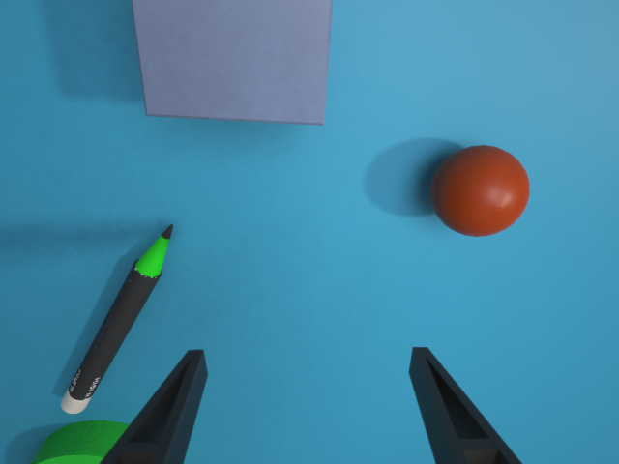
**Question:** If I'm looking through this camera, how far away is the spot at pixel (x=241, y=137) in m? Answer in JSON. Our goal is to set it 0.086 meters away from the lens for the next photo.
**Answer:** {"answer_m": 0.172}

